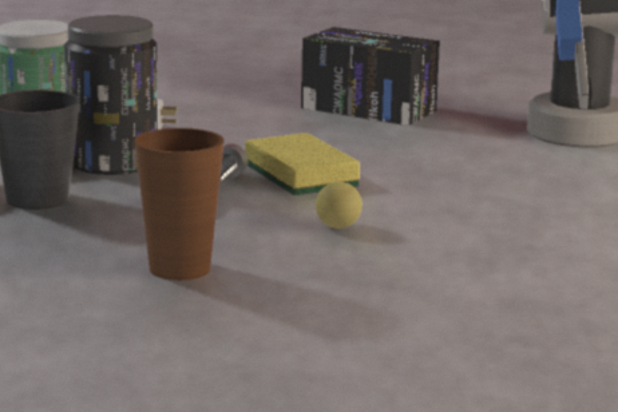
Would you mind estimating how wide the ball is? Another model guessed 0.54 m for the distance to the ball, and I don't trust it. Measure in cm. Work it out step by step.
Depth ≈ 127.8 cm
Endpoints: (323, 189), (355, 221)
Span in the image = √((355 - 323)² + (221 - 189)²) = 45 px
Focal length ≈ 1510 px
True span = depth × span in the image / focal length = 127.8 × 45 / 1510 = 3.8 cm
